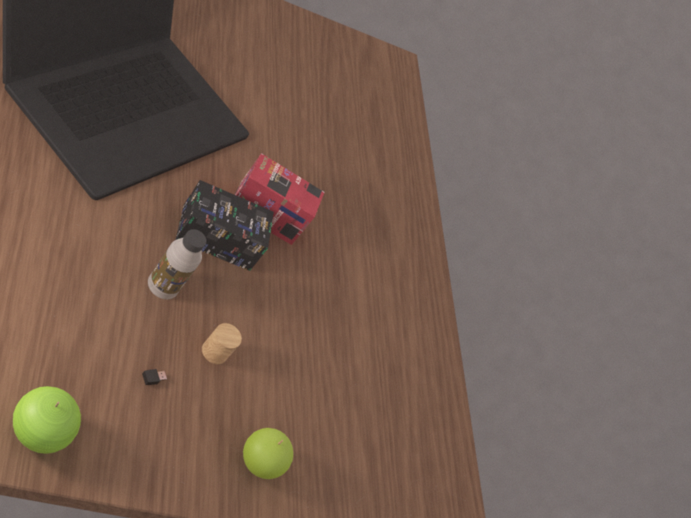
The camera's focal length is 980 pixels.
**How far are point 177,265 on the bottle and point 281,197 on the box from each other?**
0.25 m

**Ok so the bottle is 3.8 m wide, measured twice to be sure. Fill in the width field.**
I think there's been a mix-up: it looks like 0.05 m, not 3.8 m.

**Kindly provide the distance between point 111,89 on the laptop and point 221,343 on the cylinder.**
Somewhere around 0.49 m.

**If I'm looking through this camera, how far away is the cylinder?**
The camera is 1.35 m from the cylinder.

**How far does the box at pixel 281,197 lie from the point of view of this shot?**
That's 1.52 m.

